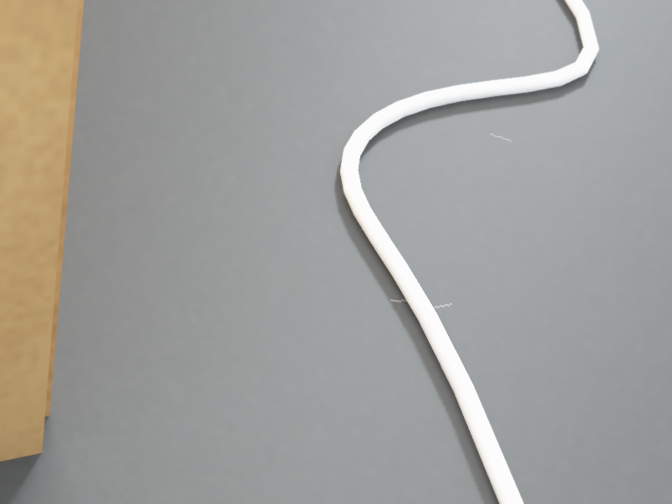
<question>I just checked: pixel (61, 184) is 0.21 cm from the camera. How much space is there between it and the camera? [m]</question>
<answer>That 0.21 cm doesn't fit this picture. I'd estimate 0.21 metres.</answer>
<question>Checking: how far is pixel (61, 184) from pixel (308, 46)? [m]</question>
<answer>about 0.159 metres</answer>
